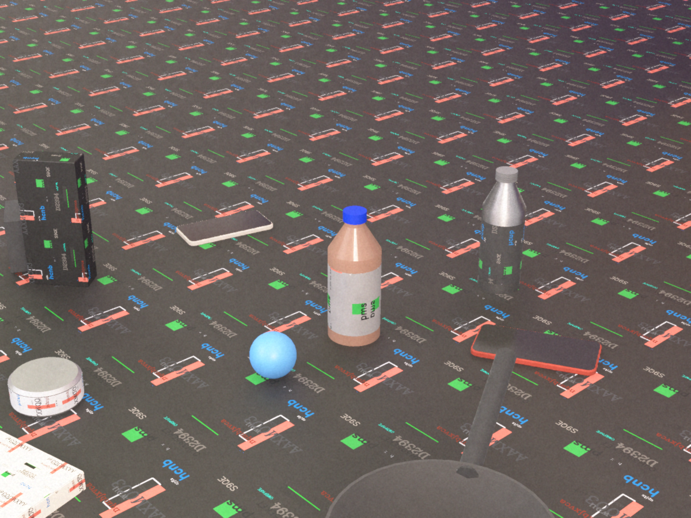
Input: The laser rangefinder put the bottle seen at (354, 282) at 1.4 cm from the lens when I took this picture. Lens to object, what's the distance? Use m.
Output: I think there's been a mix-up: it looks like 1.37 m, not 1.4 cm.
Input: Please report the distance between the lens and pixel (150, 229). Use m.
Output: ~1.73 m
